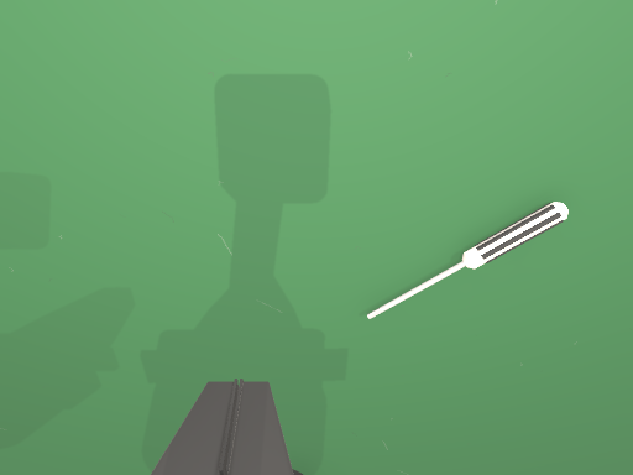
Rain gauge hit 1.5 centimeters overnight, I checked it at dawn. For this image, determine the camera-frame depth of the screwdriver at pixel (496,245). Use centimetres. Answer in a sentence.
The camera sees the screwdriver at pixel (496,245) at a depth of 23.3 centimeters.
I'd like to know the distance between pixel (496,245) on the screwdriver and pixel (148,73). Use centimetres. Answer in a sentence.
The 3D distance between pixel (496,245) on the screwdriver and pixel (148,73) comes to 19.7 centimeters.
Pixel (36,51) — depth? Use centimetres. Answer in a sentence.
Relative to the camera, pixel (36,51) sits at a depth of 17.5 centimeters.
